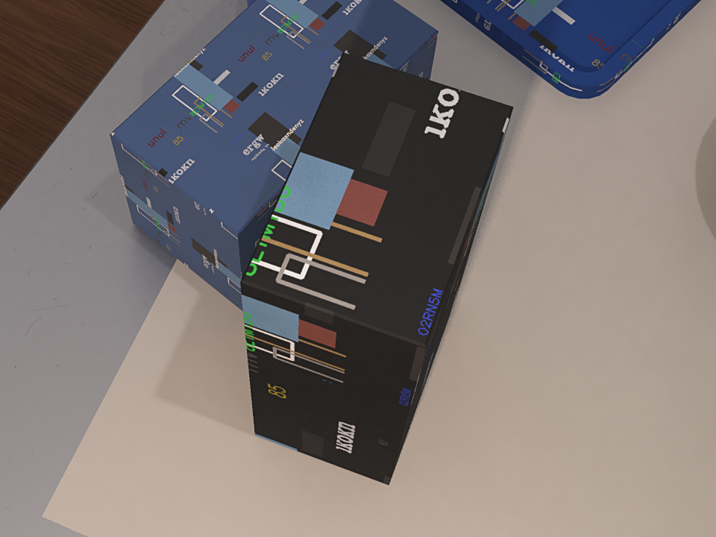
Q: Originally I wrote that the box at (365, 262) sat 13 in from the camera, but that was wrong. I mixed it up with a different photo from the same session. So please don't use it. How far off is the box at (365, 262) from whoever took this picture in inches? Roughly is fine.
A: 15
